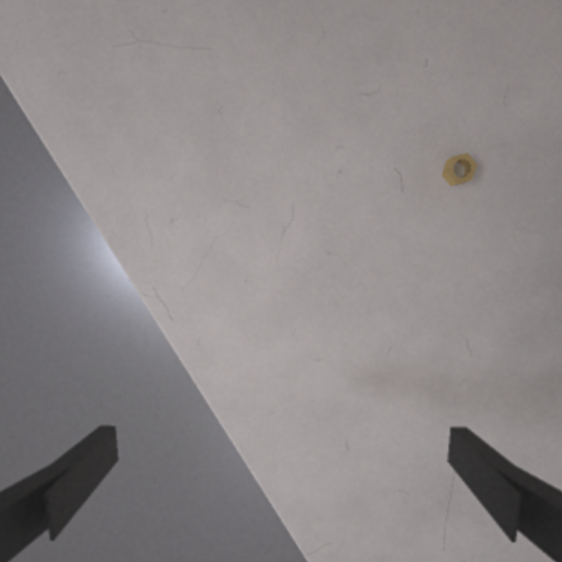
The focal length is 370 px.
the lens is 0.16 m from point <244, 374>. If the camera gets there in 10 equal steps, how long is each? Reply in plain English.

It works out to 0.016 m.

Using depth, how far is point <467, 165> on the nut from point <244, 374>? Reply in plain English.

Straight line: 0.124 m.

